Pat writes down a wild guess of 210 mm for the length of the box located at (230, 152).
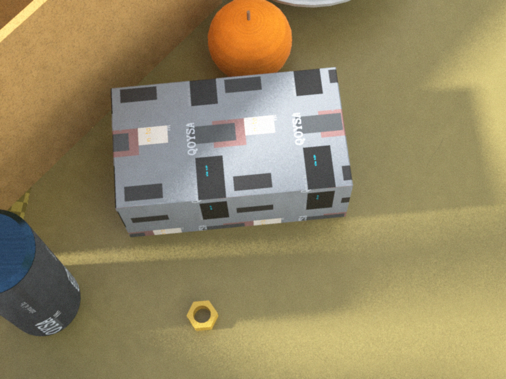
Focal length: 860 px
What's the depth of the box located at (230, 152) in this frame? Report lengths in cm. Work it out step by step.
Physical span ≈ 16.2 cm
Edge pixels: (114, 163), (346, 141)
Apparent span = √((346 - 114)² + (163 - 141)²) = 233 px
Distance from the camera = focal length × physical span / apparent span = 860 × 16.2 / 233 = 59.8 cm
